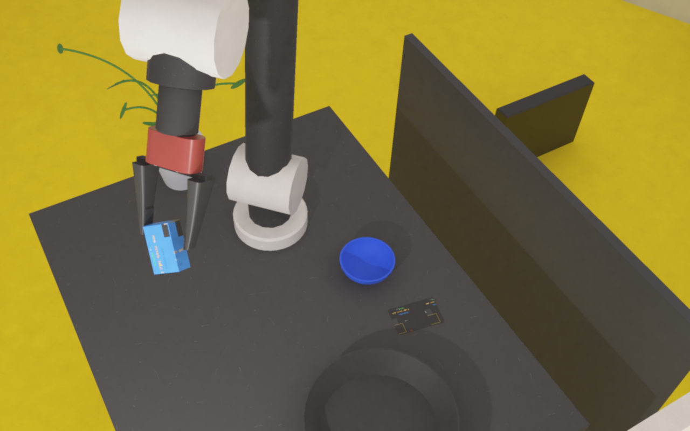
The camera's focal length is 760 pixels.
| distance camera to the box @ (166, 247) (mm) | 952 |
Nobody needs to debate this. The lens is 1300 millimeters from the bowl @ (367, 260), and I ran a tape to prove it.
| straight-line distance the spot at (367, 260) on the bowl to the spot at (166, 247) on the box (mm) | 482 |
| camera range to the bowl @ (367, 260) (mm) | 1300 |
